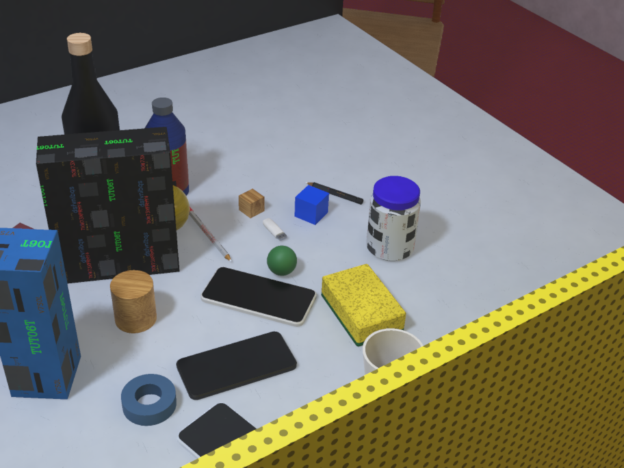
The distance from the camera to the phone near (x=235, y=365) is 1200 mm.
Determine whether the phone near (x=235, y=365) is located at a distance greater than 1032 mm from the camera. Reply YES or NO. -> YES.
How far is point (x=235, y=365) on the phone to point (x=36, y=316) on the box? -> 278 mm.
